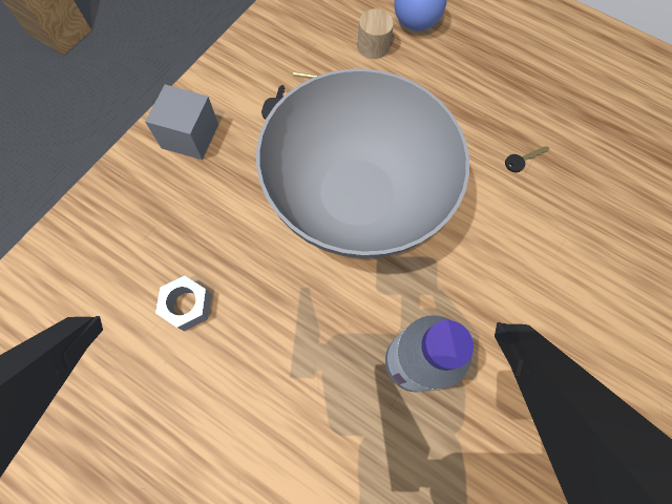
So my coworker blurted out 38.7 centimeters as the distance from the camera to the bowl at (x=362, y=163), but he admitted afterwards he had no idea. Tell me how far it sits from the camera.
43.7 centimeters
